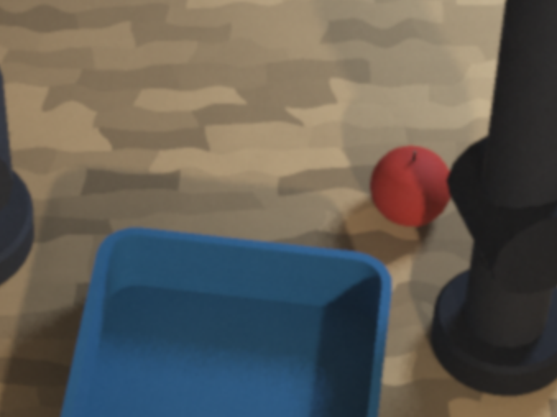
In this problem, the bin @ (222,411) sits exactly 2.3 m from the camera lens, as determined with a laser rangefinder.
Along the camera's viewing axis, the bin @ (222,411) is 2.3 m out.
